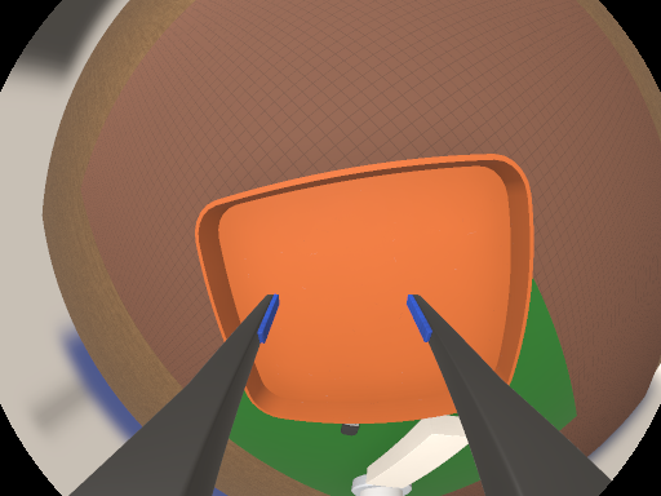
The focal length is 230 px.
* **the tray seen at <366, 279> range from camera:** 151 mm
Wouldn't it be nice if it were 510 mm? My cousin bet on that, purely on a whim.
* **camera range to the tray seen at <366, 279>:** 151 mm
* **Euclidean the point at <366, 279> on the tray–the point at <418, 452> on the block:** 190 mm
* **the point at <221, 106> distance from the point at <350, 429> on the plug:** 321 mm
